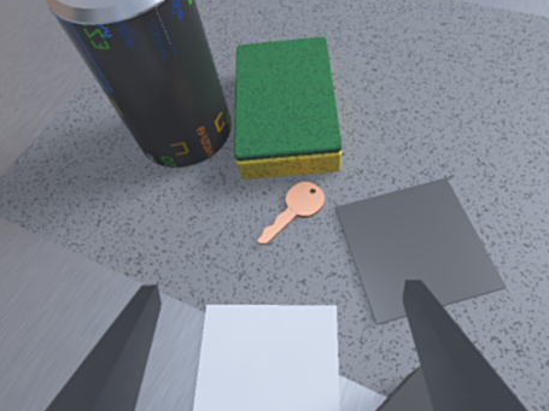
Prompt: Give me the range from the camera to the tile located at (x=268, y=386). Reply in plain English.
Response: In camera coordinates, the tile located at (x=268, y=386) has a depth of 20.9 centimetres.

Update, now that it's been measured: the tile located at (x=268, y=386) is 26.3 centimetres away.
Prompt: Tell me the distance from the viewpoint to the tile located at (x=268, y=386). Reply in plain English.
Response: The tile located at (x=268, y=386) is at a depth of 26.3 centimetres.

